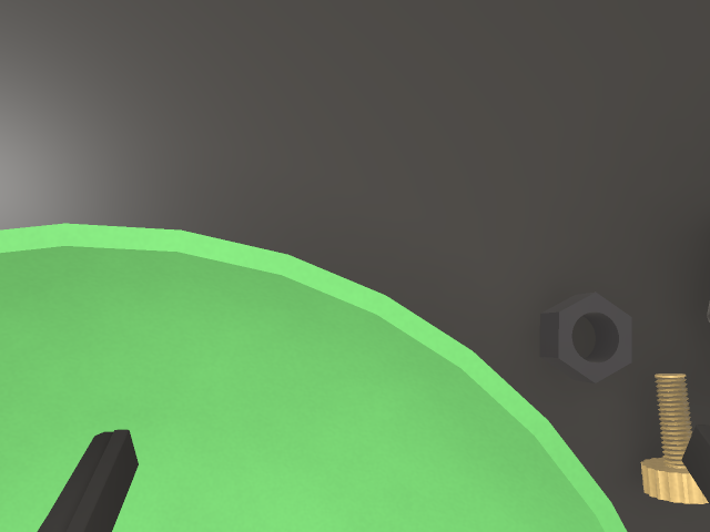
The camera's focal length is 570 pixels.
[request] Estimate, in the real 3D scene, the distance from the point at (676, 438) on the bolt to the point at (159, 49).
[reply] 13.3 centimeters
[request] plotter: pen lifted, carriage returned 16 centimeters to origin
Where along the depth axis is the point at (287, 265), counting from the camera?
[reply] 7.8 centimeters
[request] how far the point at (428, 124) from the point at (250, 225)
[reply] 4.5 centimeters
